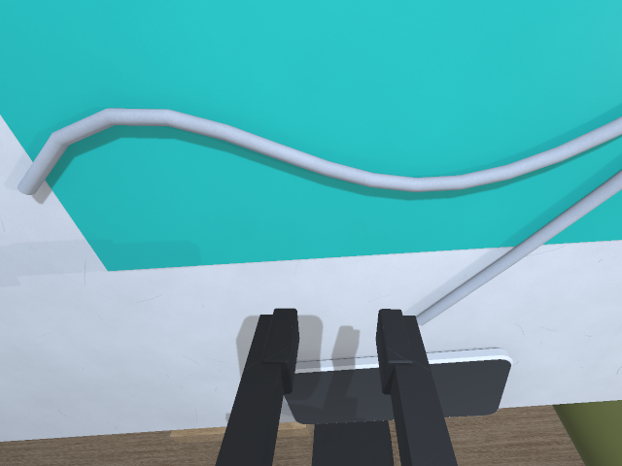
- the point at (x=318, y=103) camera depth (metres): 0.11
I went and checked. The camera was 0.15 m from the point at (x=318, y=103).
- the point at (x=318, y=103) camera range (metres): 0.15
